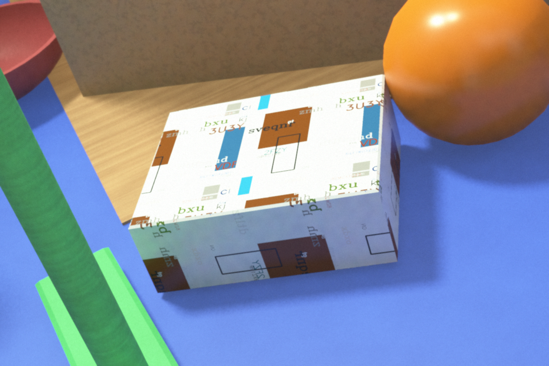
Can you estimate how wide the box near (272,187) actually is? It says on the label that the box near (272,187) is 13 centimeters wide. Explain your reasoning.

Real size = 13.0 cm (given)
There's nothing to calculate: the width is 13.0 cm.
